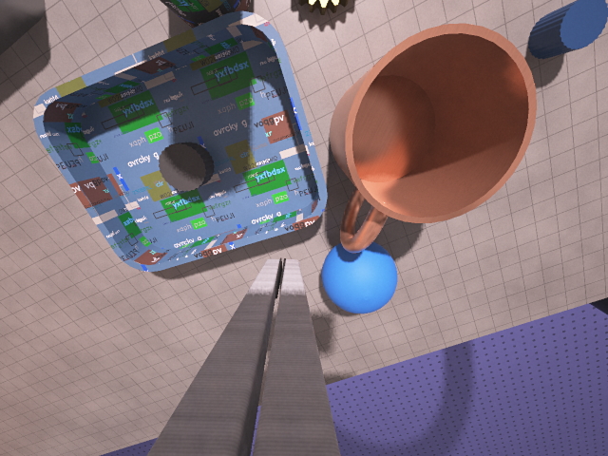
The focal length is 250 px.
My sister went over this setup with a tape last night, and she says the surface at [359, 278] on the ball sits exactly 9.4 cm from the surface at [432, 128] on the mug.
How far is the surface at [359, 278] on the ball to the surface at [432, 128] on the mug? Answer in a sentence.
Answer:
The segment joining the surface at [359, 278] on the ball and the surface at [432, 128] on the mug has a length of 9.4 cm.
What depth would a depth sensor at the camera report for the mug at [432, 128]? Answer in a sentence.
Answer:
The mug at [432, 128] has a depth from the camera of 14.3 cm.
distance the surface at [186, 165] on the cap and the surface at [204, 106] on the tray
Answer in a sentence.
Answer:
In the real scene, the surface at [186, 165] on the cap and the surface at [204, 106] on the tray are separated by 3.5 cm, point to point.
